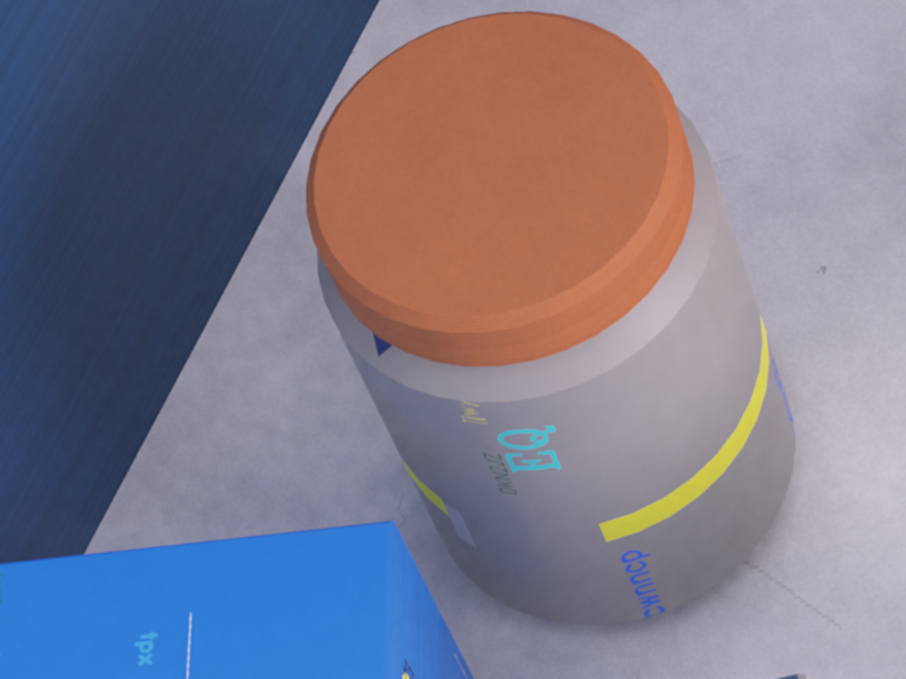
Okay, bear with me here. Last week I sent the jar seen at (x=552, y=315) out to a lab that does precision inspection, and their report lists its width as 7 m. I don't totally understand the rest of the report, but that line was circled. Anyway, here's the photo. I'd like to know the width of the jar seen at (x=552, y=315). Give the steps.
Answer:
7 m can't be right, so I'll go by the picture.
Depth: about 69.2 cm
Endpoints: (375, 406), (733, 230)
Span in the image = sqrt((733 - 375)^2 + (406 - 230)^2) = 399 px
Focal length: about 3920 px
Physical span = depth * span in the image / focal length = 69.2 * 399 / 3920 = 7.0 cm
